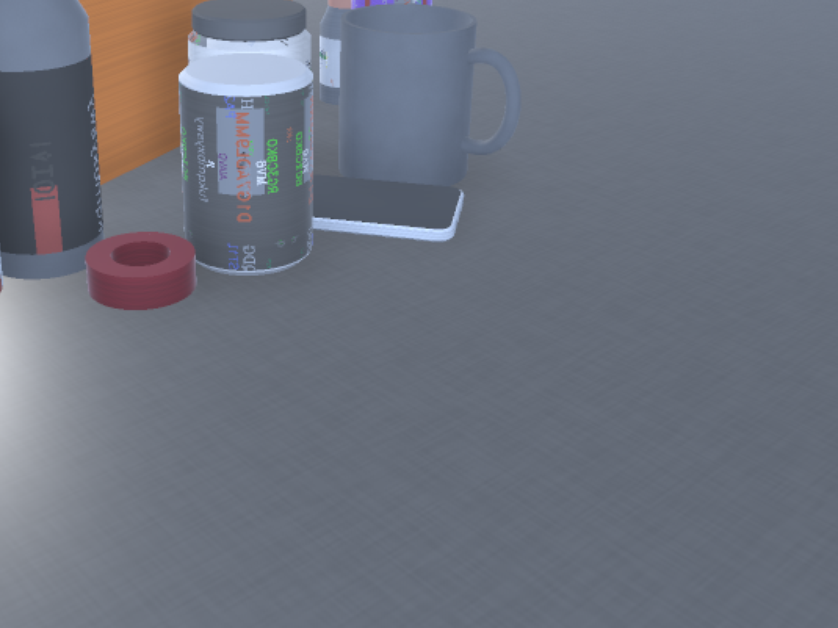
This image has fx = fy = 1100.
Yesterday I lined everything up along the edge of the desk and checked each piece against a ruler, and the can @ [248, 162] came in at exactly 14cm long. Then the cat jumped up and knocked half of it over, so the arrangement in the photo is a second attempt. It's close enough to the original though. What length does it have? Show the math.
True size ≈ 14.0 cm (given)
Answer: 14.0 cm
